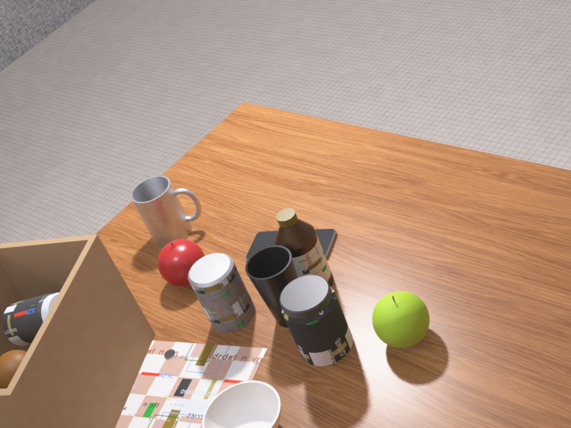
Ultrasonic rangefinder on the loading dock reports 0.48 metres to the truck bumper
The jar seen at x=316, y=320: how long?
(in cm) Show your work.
Distance ≈ 135.8 cm
Opposite edges: (298, 278), (333, 362)
Apparent span = √((333 - 298)² + (362 - 278)²) = 91 px
Focal length ≈ 960 px
True span = distance × apparent span / focal length = 135.8 × 91 / 960 = 12.9 cm
